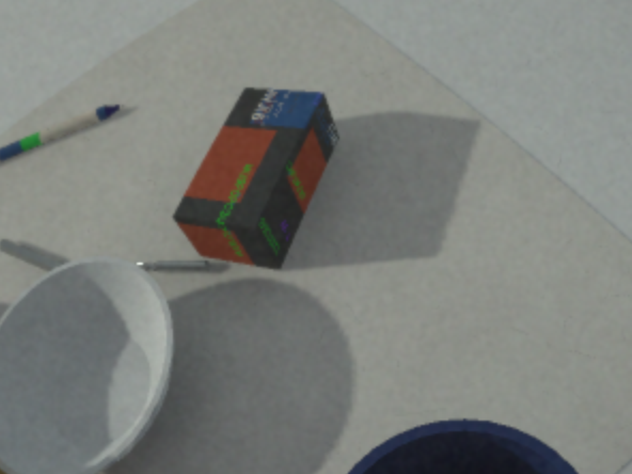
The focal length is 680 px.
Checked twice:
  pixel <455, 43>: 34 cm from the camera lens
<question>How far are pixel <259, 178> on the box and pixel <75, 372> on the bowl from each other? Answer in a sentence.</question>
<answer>Pixel <259, 178> on the box and pixel <75, 372> on the bowl are 11.5 cm apart.</answer>
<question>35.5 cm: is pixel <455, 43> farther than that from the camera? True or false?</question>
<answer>False.</answer>
